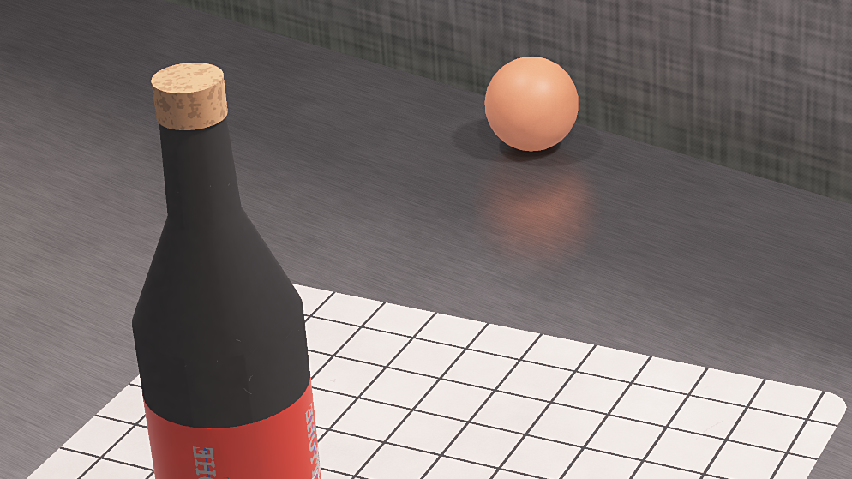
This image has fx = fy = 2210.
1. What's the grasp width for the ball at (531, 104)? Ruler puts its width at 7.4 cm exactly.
7.4 cm
